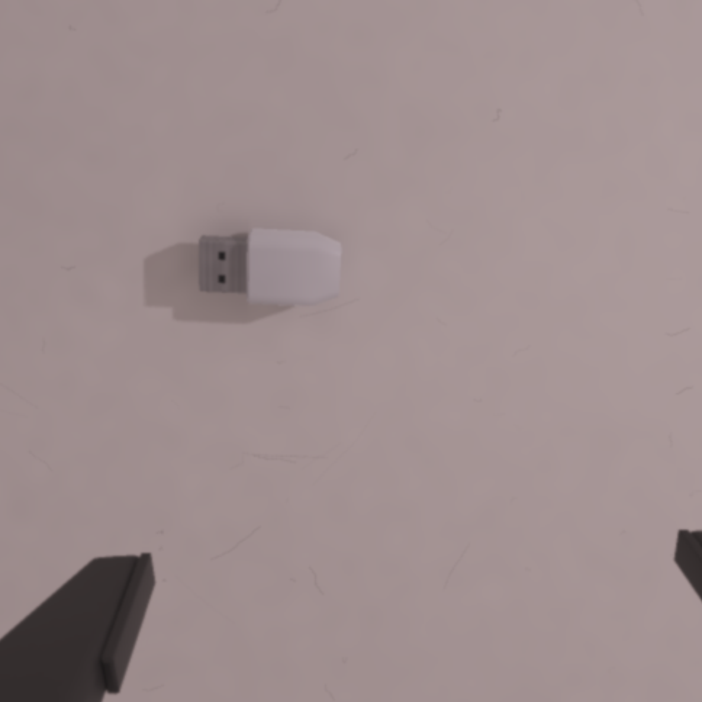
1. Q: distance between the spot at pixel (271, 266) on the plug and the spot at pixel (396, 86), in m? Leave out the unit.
0.049
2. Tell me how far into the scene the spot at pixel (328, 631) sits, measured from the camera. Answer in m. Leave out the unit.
0.22
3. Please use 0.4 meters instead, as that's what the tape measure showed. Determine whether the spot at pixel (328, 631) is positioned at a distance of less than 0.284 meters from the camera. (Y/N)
N
